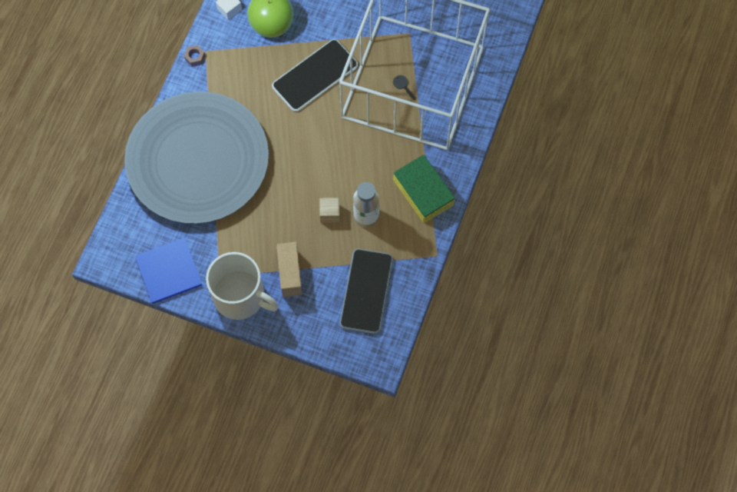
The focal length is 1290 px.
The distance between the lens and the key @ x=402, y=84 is 7.6 feet.
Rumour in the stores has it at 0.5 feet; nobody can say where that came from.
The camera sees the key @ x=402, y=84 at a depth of 7.6 feet.
